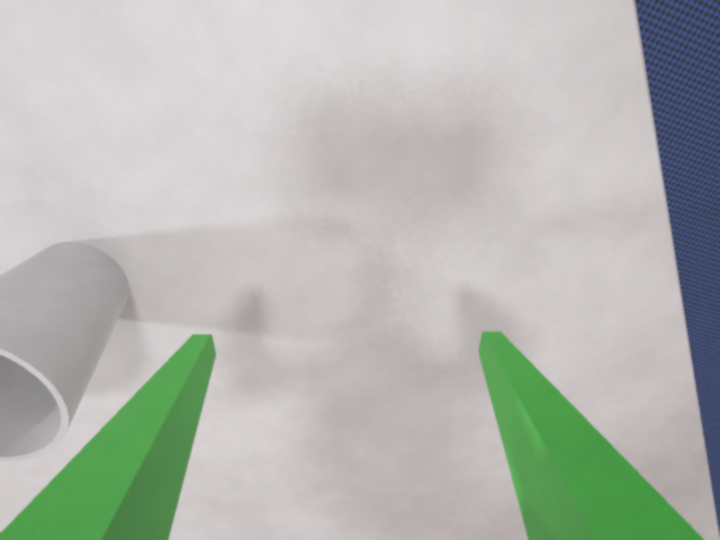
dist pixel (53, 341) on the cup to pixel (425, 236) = 18.9 cm
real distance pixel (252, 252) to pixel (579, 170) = 18.7 cm
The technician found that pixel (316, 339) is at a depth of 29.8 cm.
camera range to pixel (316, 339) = 29.8 cm
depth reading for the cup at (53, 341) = 19.3 cm
